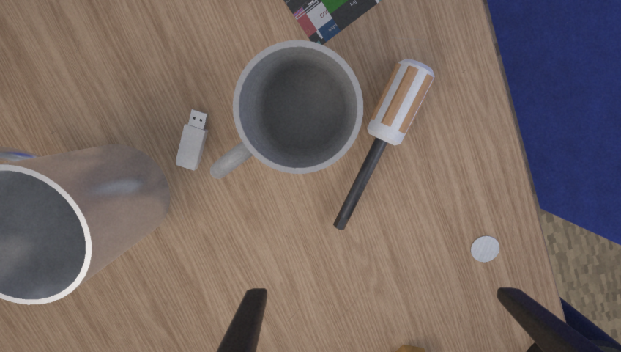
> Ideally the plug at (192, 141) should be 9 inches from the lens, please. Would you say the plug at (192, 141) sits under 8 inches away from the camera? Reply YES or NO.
NO
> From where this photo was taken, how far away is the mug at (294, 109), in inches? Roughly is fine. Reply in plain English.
Somewhere near 9 inches.
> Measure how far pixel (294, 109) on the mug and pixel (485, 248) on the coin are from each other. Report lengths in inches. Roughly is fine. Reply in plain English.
The distance is about 7 inches.
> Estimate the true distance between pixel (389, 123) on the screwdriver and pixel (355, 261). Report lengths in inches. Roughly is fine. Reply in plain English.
About 5 inches, straight-line.
